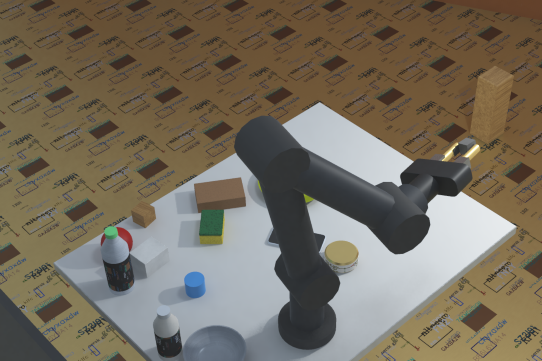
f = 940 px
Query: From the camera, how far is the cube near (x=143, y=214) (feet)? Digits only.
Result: 8
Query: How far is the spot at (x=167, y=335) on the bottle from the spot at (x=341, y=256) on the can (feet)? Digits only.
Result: 1.6
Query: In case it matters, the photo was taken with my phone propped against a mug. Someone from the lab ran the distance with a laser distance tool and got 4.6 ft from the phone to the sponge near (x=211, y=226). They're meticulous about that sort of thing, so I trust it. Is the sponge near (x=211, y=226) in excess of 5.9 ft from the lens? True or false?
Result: False.
